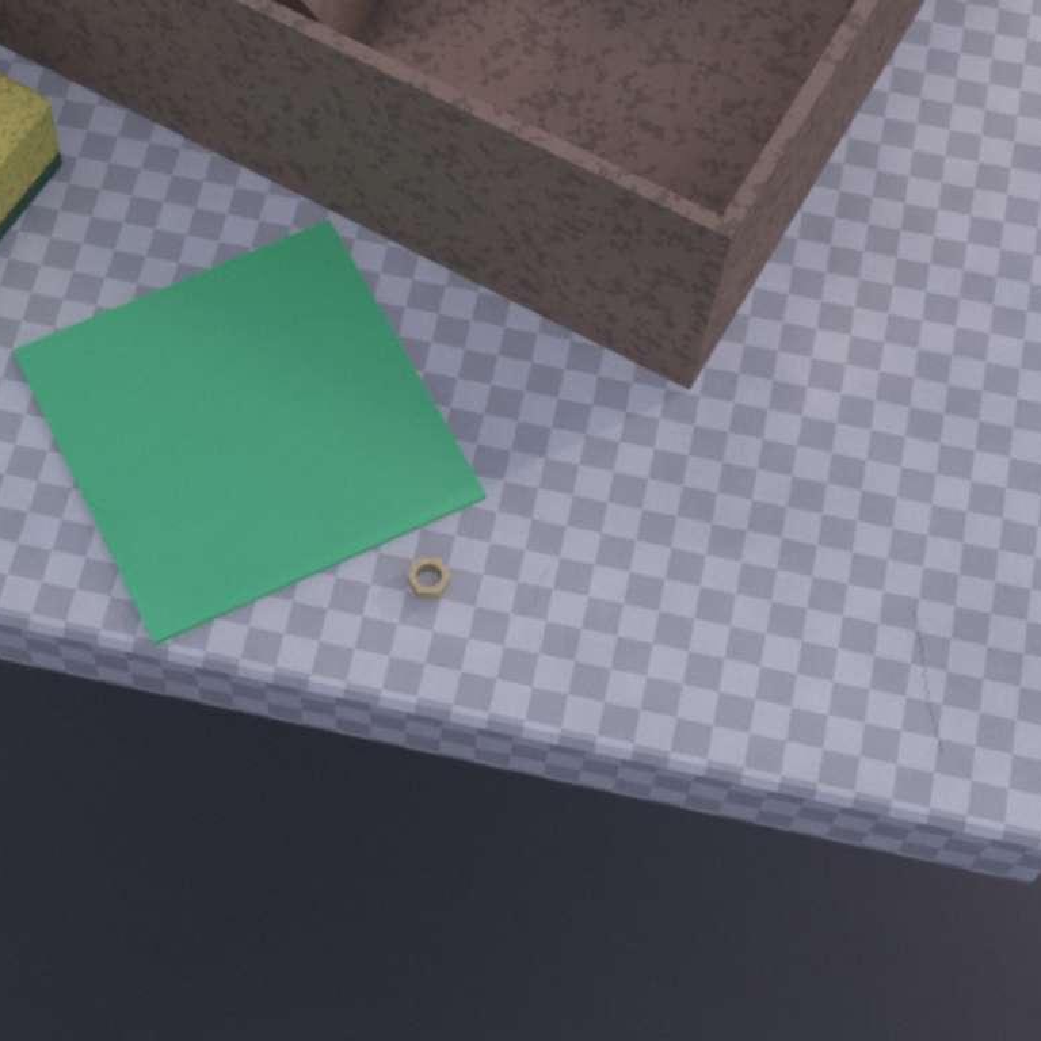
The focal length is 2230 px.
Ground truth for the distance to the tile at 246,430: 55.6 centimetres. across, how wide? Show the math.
Distance = 55.6 cm (from the question)
Edge pixels: (85, 497), (405, 354)
Size in the image = √((405 − 85)² + (497 − 354)²) = 350 px
Physical size = distance × size in the image / focal length = 55.6 × 350 / 2230 = 8.7 cm
